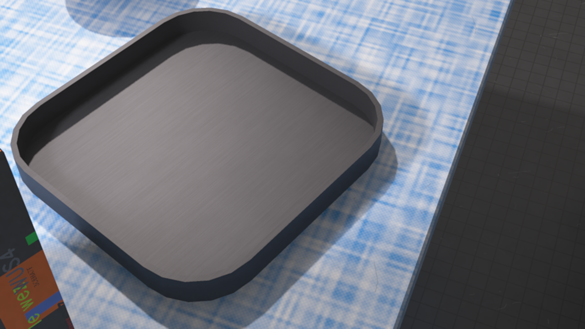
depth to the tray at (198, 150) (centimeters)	60.5
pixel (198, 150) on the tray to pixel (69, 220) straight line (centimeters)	10.6
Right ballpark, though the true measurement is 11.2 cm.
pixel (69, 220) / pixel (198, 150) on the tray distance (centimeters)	11.2
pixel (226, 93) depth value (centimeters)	68.1
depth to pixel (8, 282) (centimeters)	40.8
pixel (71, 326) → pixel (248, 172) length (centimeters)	20.1
